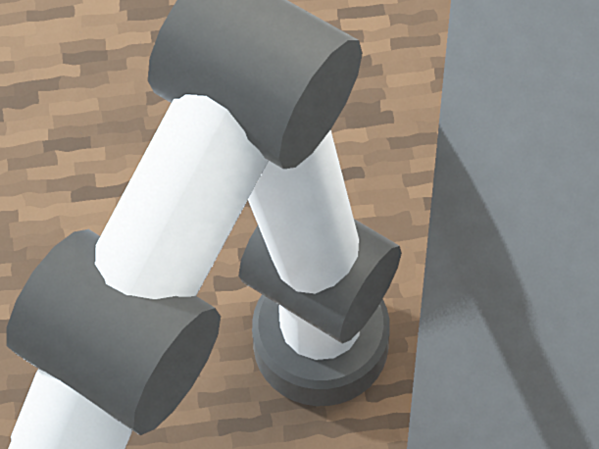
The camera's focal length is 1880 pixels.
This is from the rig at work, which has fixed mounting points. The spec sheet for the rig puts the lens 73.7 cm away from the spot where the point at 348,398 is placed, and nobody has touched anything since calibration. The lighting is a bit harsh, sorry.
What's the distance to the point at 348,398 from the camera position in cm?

73.7

